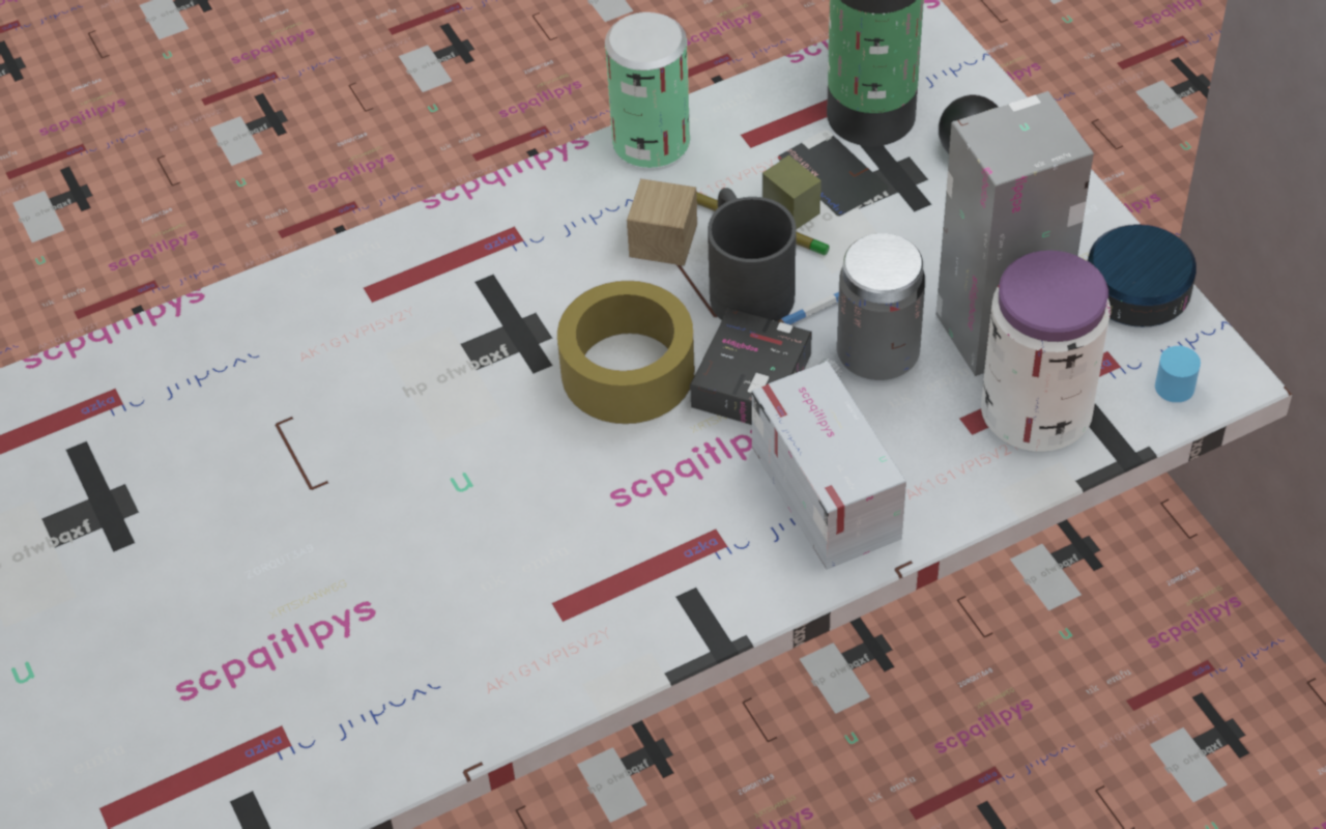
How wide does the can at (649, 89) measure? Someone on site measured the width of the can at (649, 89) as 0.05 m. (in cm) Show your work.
Real size = 5.0 cm (your figure)
No estimate is needed, so the answer is 5.0 cm.
